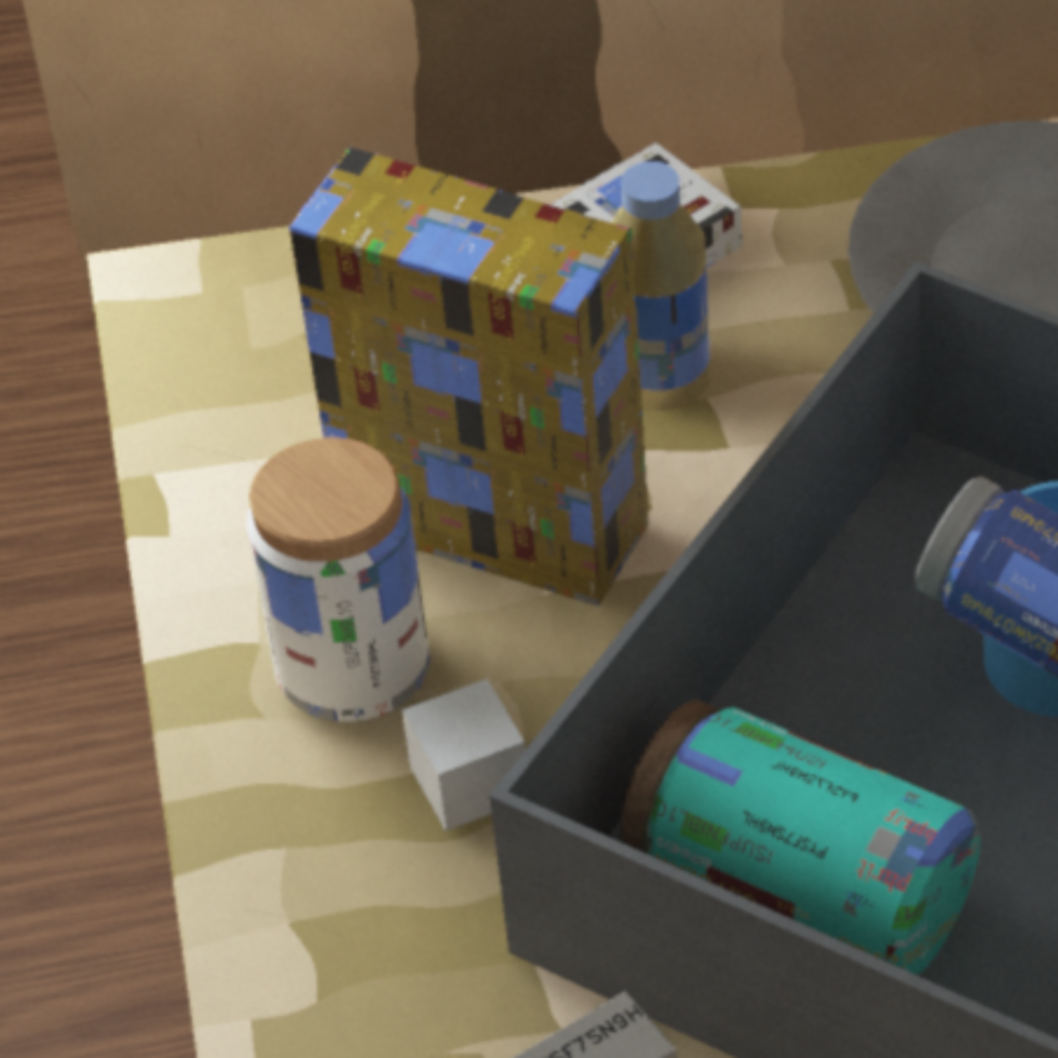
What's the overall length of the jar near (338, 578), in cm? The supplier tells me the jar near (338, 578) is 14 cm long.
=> I'll go with the given 14 cm.
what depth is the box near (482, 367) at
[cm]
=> 163 cm.
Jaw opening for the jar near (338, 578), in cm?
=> 7 cm wide.
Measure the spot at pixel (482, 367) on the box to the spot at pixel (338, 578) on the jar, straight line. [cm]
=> It comes to 12 cm.
